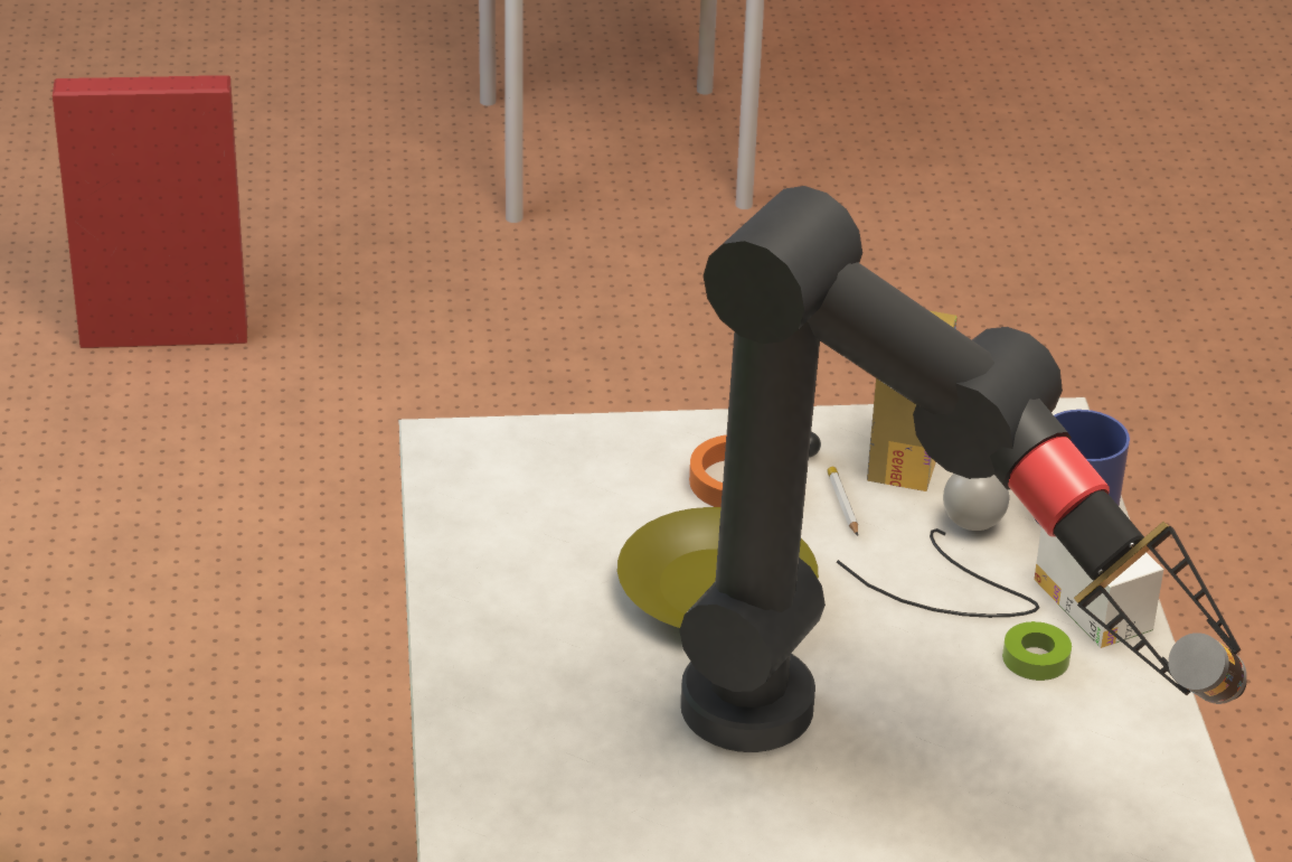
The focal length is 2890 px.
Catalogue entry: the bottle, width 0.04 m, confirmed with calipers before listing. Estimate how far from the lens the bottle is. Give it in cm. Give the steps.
True size ≈ 4.0 cm, as given
Edges: (1192, 692), (1223, 646)
Size in pixels = √((1223 − 1192)² + (692 − 646)²) = 55 px
Distance = focal length × true size / size in pixels = 2890 × 4.0 / 55 = 210.2 cm
